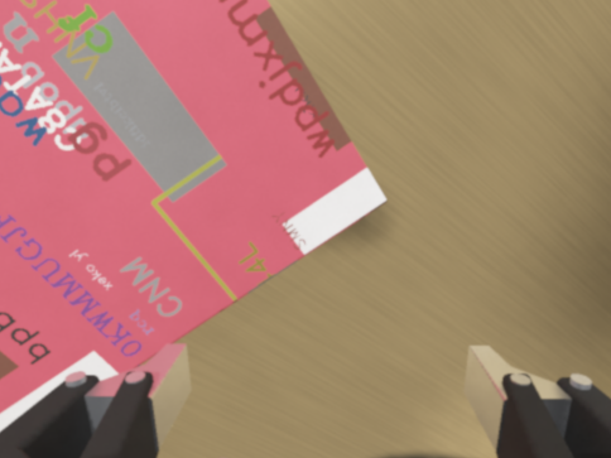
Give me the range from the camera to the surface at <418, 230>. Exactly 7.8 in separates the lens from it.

7.8 in

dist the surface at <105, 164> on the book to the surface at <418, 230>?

5.5 in

